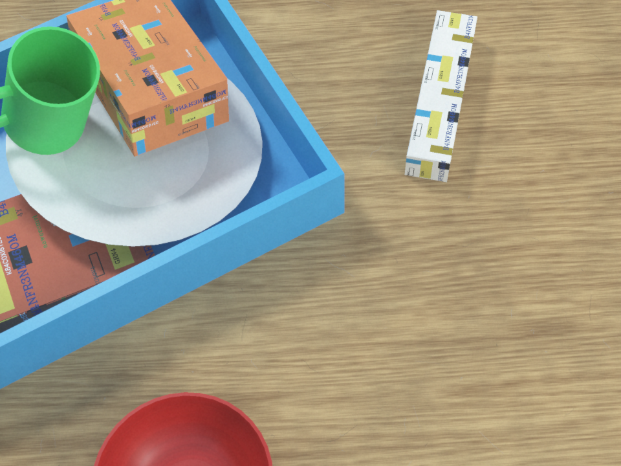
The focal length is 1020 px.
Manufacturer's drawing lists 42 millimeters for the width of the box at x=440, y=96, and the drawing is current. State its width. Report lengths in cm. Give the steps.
True span = 4.2 cm (your figure)
No estimate is needed, so the answer is 4.2 cm.
